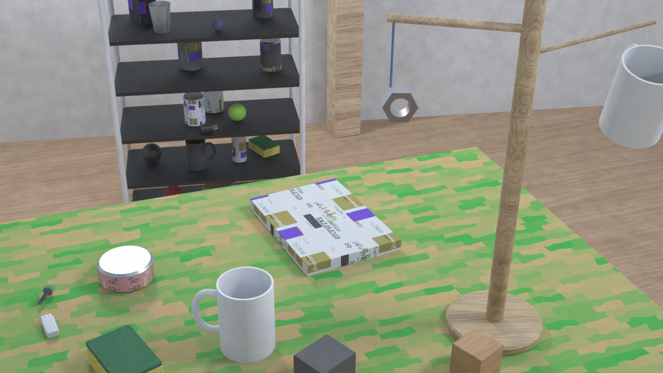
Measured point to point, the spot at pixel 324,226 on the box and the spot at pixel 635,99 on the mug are 58 cm apart.
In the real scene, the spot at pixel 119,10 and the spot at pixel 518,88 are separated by 278 cm, point to point.
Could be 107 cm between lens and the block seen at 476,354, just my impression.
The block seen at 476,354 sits 108 cm from the camera.
